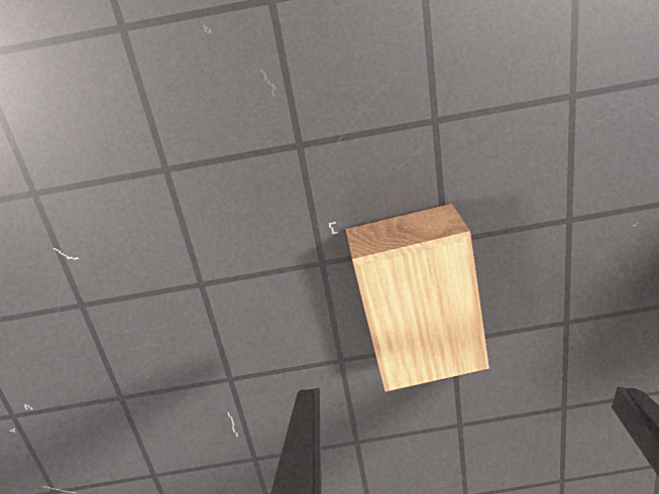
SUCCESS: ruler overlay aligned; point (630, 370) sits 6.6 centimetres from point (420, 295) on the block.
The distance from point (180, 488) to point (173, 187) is 8.2 centimetres.
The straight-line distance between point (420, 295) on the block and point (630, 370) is 6.6 centimetres.
